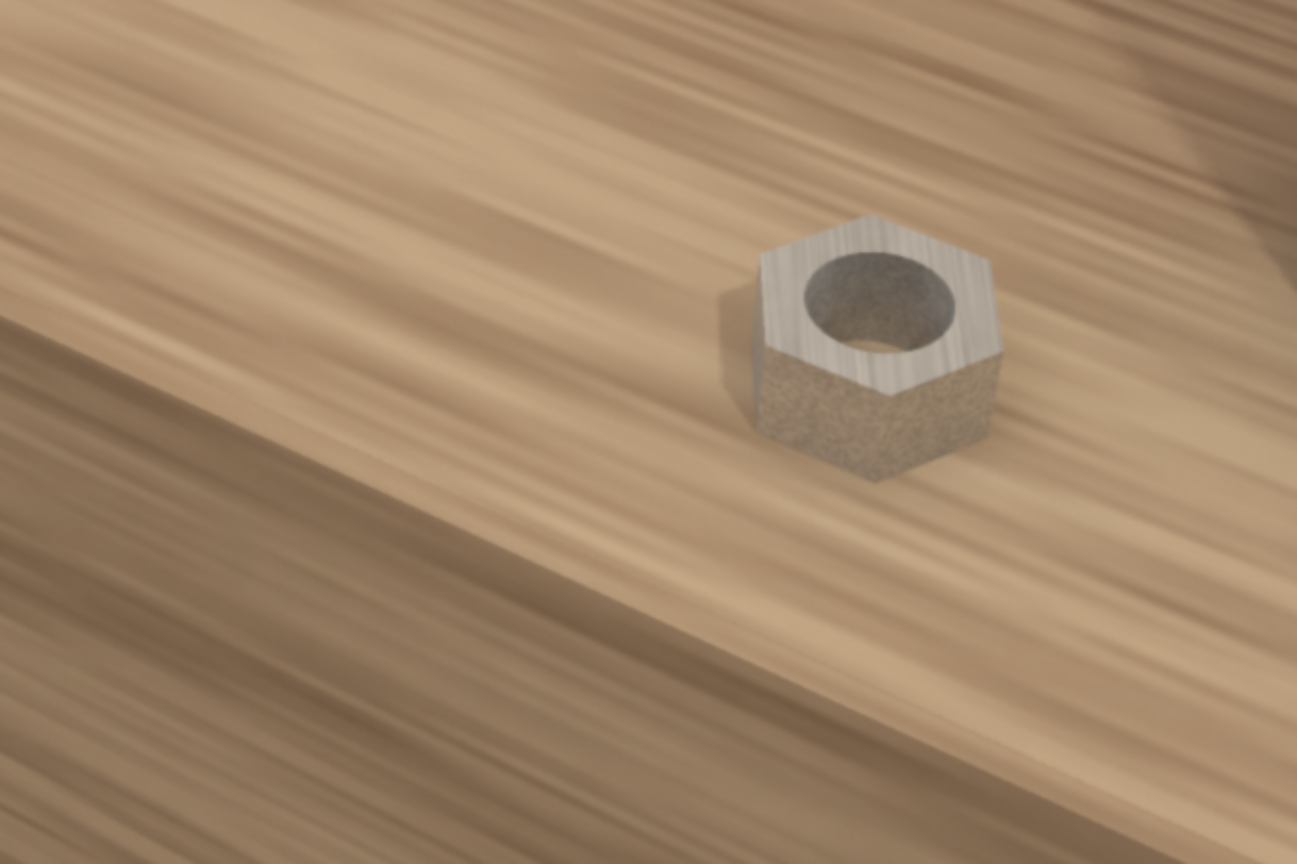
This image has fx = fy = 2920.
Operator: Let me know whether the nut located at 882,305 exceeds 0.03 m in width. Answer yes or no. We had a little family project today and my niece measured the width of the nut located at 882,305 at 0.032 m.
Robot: Yes.
